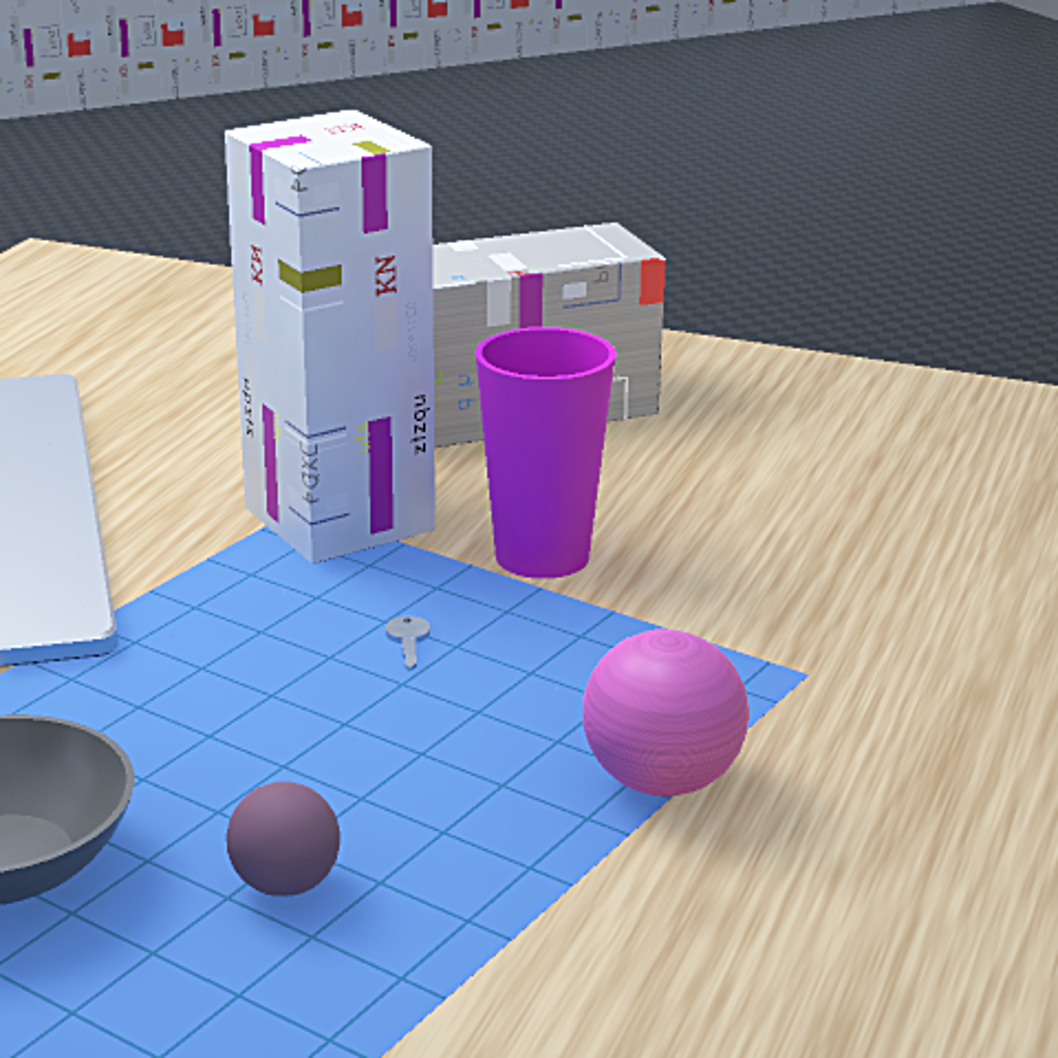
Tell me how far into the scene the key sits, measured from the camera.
Around 38.2 inches
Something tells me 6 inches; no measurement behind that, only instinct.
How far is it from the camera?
Around 38.2 inches
